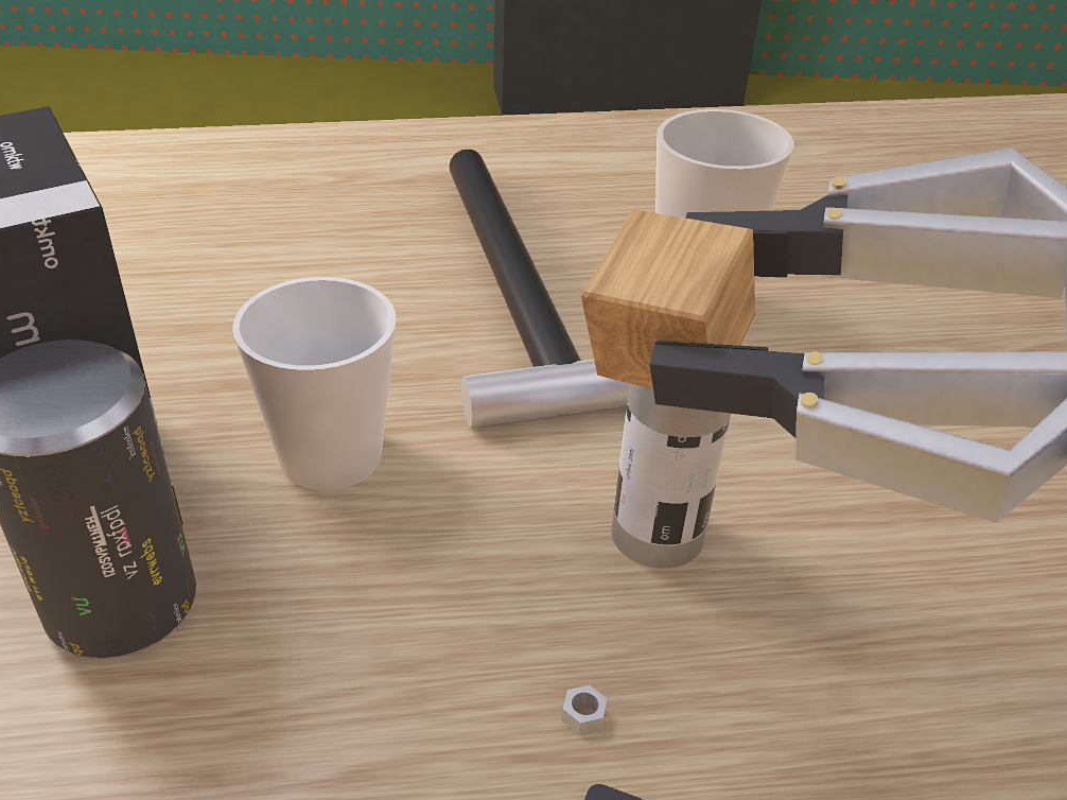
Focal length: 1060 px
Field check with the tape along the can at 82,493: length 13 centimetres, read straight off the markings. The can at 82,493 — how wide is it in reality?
6.3 centimetres wide.
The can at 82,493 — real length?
It's 13 centimetres long.
